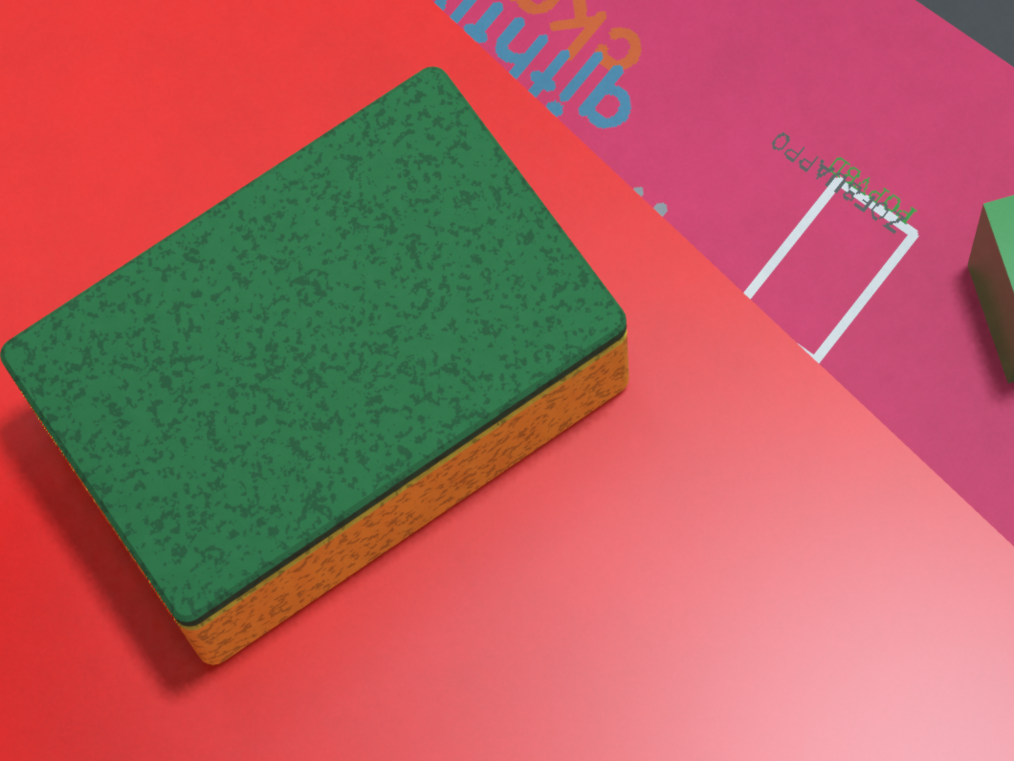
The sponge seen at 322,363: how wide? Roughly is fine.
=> 4 inches
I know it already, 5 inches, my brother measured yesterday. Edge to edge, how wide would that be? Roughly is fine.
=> 5 inches
